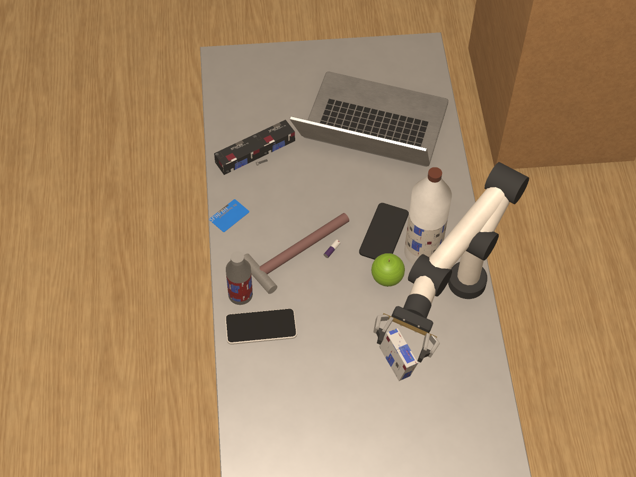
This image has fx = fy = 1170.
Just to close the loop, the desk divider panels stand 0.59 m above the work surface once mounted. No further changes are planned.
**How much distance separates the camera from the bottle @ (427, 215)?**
about 2.56 m

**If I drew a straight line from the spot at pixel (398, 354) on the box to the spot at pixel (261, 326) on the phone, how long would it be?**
about 0.38 m

